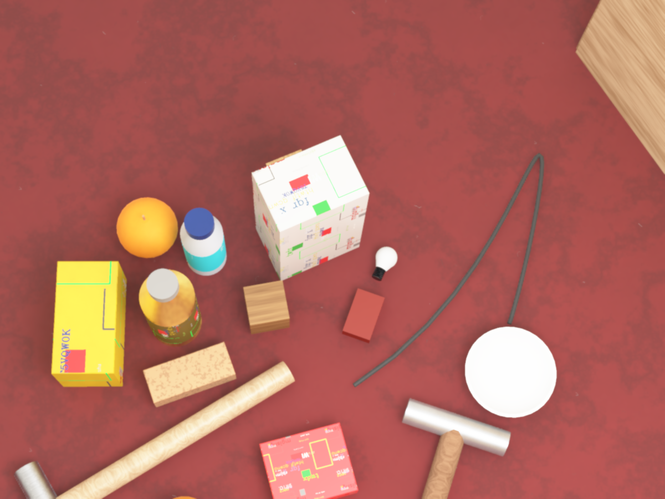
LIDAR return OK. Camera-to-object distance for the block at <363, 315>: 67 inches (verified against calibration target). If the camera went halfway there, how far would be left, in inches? 33.5 inches
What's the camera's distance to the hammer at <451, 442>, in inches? 64.7 inches
